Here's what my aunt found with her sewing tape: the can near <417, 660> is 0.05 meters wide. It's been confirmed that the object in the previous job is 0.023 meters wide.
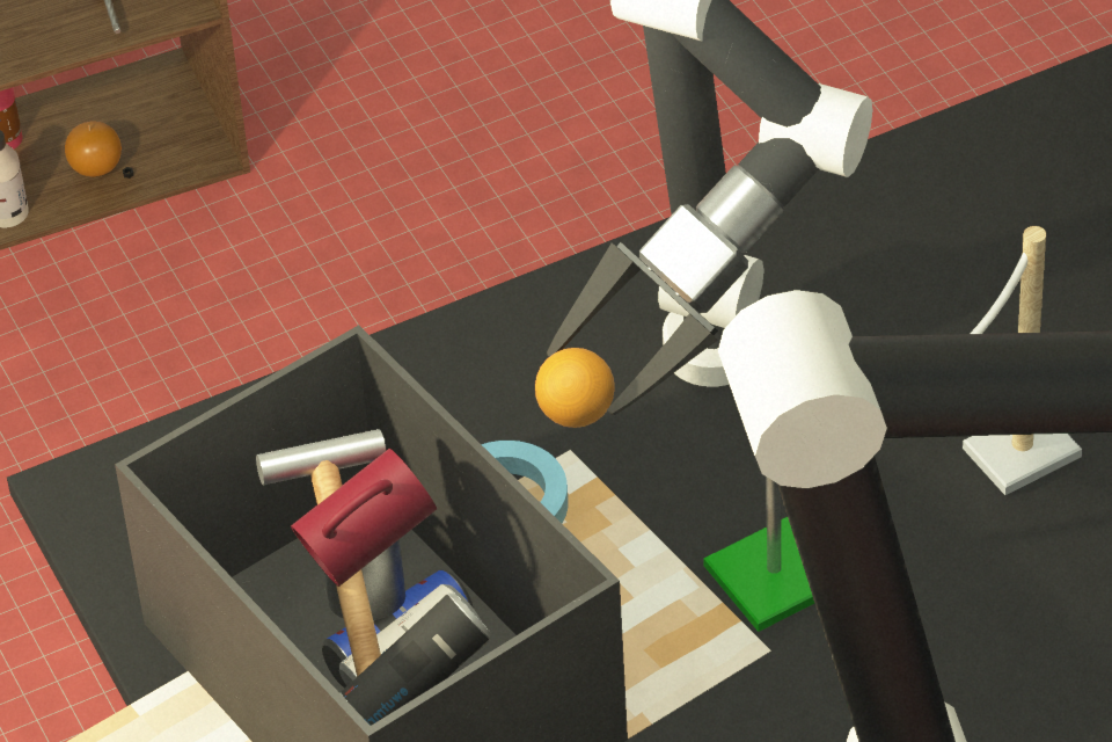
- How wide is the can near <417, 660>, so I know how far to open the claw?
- 0.05 meters
